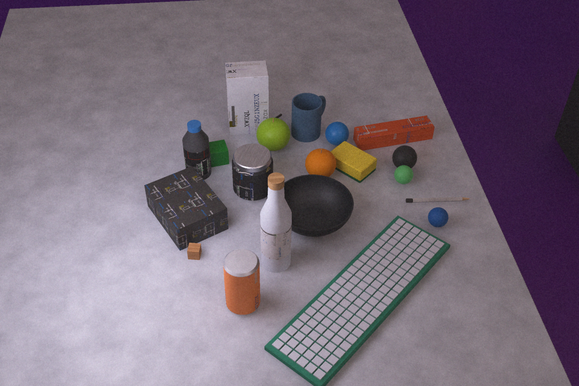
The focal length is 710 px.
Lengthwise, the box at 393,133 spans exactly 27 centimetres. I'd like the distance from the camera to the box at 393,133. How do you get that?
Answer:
True size = 27.0 cm (as stated)
Opposite edges: (353, 139), (434, 126)
Apparent size = √((434 - 353)² + (139 - 126)²) = 82 px
Depth = focal length × true size / apparent size = 710 × 27.0 / 82 = 233.8 cm
